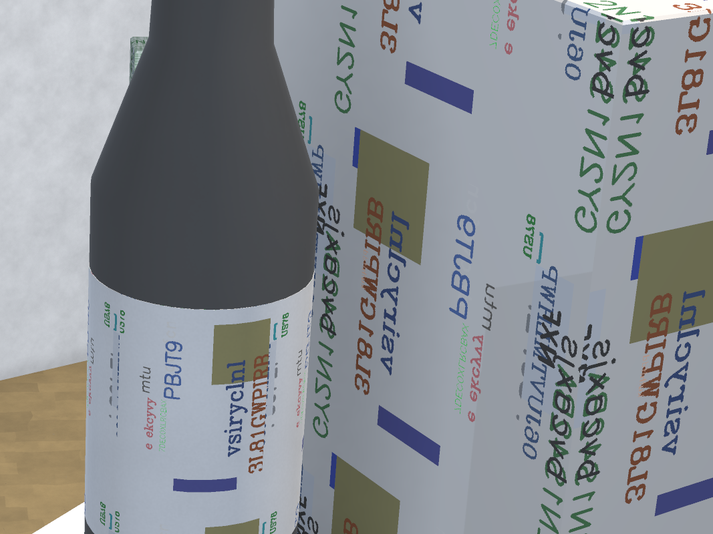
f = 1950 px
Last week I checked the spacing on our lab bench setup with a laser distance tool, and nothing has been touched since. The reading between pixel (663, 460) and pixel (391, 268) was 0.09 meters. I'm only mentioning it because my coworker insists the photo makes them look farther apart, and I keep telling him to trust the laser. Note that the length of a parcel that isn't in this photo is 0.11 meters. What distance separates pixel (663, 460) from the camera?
That's 0.505 meters.
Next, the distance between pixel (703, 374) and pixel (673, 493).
Straight line: 0.034 meters.
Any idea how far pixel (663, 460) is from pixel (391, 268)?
From what you told me, 0.09 meters.
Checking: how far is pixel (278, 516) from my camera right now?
The depth is 0.529 meters.
